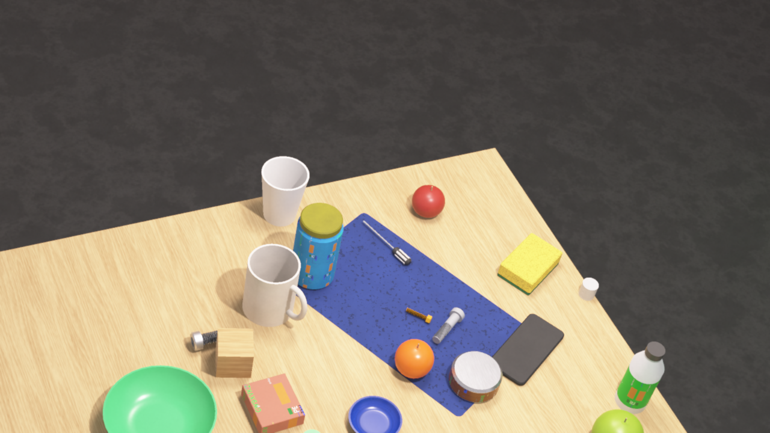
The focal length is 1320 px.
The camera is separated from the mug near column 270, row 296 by 2.14 meters.
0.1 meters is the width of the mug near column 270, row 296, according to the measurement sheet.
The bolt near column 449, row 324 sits 2.46 meters from the camera.
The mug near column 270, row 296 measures 0.1 meters across.
